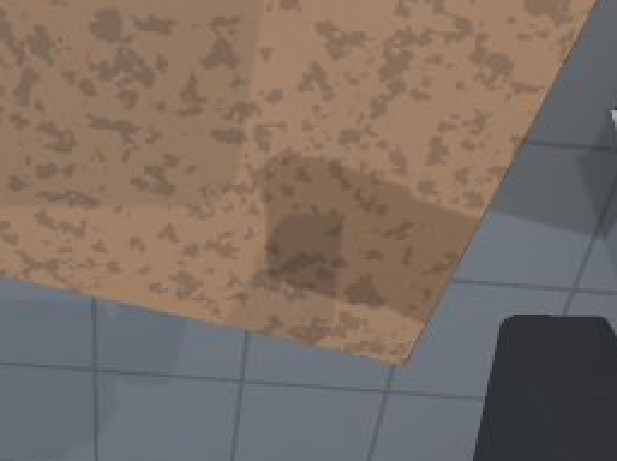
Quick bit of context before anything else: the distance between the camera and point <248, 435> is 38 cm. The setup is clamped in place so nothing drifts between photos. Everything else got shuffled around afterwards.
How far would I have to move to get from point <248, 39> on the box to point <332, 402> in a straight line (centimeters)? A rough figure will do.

24

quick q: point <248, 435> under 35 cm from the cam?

no

